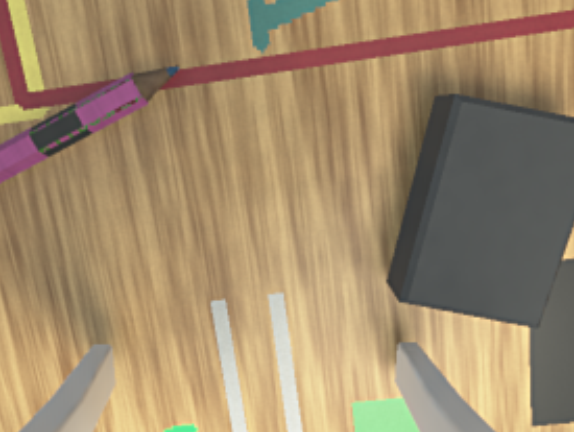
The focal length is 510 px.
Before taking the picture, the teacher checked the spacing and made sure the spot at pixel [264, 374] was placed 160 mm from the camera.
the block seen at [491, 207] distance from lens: 130 mm
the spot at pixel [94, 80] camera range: 142 mm
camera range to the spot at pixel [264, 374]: 160 mm
